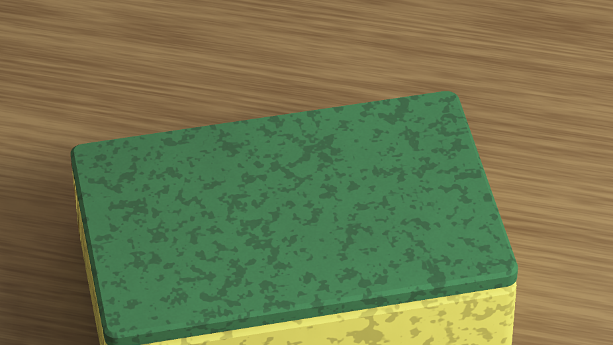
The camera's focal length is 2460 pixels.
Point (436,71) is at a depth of 753 mm.
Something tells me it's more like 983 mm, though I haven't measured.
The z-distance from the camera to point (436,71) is 753 mm.
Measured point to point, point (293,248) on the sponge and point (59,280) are 77 mm apart.
